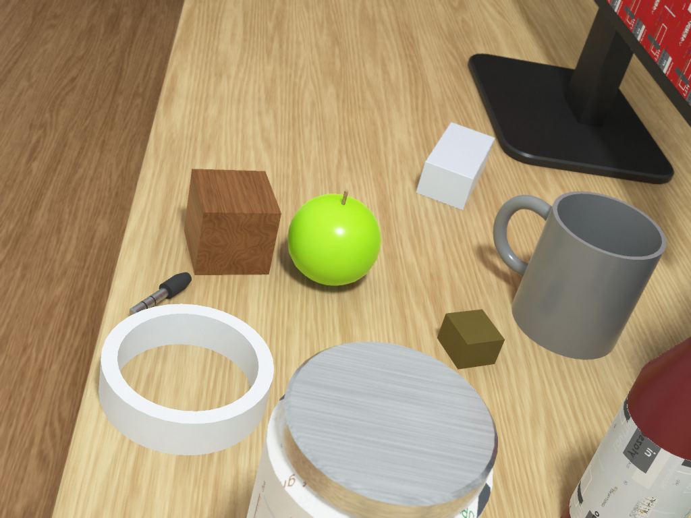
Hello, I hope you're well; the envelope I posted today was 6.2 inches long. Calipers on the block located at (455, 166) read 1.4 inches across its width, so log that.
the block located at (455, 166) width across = 1.4 inches
